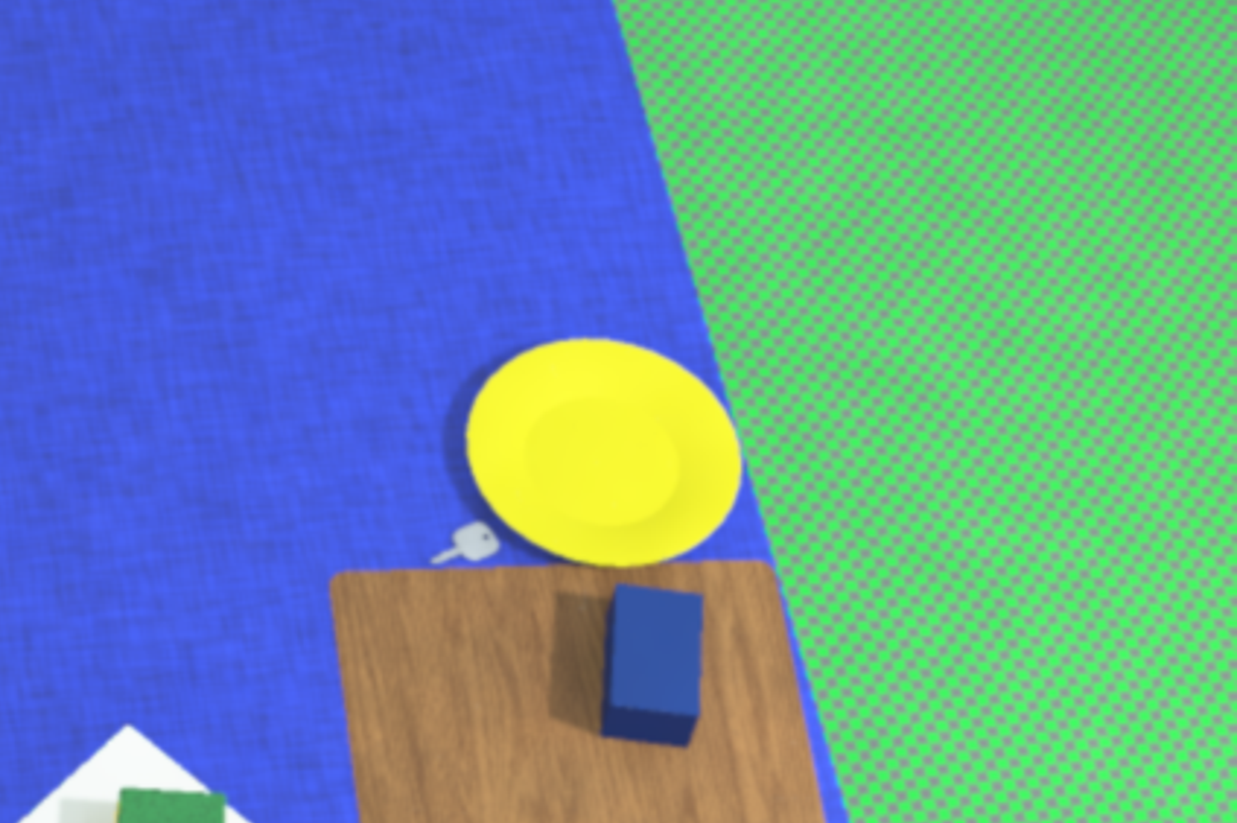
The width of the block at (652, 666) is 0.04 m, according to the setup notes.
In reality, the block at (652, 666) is 0.04 m wide.
